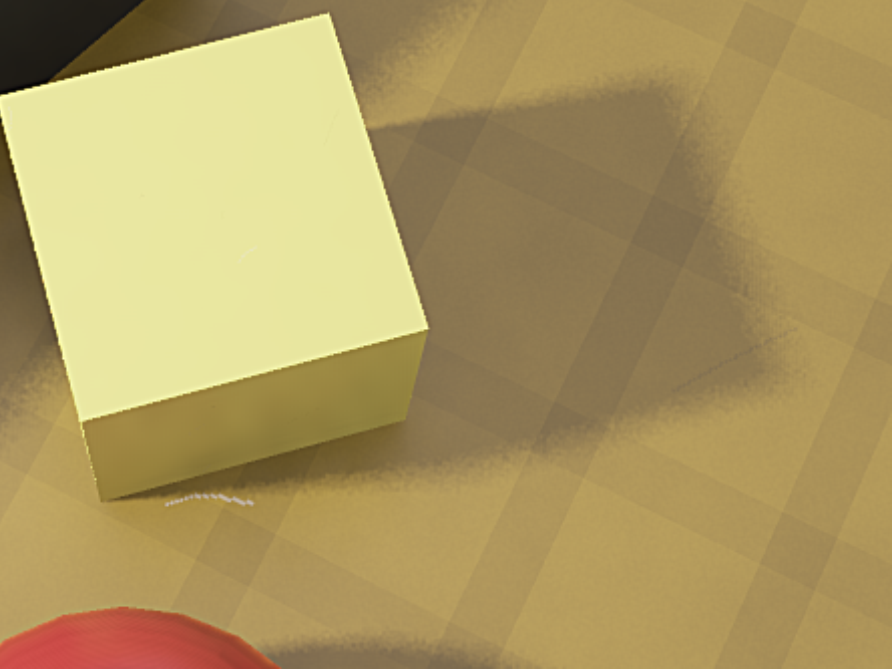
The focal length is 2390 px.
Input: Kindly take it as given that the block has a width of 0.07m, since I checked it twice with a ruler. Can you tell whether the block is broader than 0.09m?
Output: no
